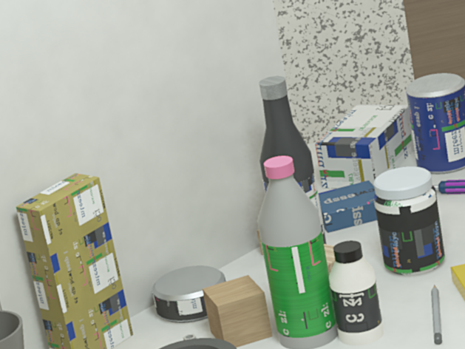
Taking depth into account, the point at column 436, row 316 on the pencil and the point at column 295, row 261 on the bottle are 0.6 ft apart.
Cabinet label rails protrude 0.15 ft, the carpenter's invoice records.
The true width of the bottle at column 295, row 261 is 0.2 ft.
